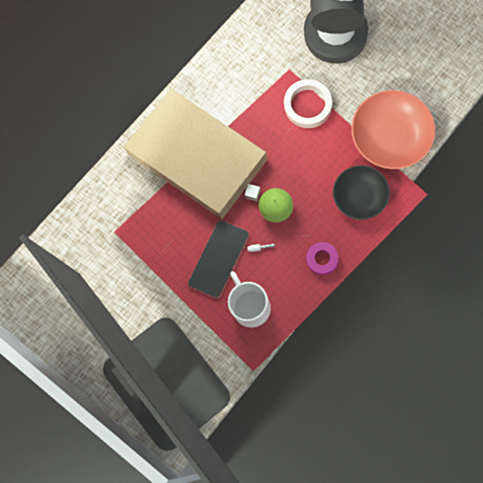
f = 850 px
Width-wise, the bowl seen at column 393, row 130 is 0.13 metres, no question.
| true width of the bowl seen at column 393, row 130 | 0.13 metres |
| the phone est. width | 0.05 metres |
